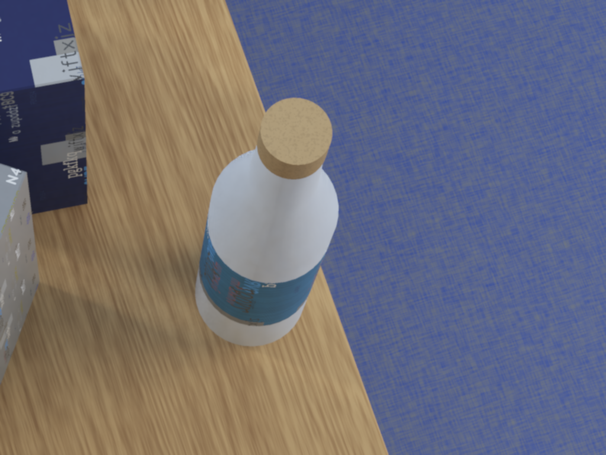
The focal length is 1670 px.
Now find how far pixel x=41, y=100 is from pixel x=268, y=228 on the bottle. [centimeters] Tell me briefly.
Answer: The vector from pixel x=268, y=228 on the bottle to pixel x=41, y=100 has a length of 12.2 centimetres.
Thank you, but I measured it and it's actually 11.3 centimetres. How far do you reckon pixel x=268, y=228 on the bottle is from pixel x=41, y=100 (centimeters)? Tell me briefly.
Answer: Going straight from pixel x=268, y=228 on the bottle to pixel x=41, y=100 covers 11.3 centimetres.
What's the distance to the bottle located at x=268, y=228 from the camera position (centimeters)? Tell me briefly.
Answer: The bottle located at x=268, y=228 sits 69.3 centimetres from the camera.
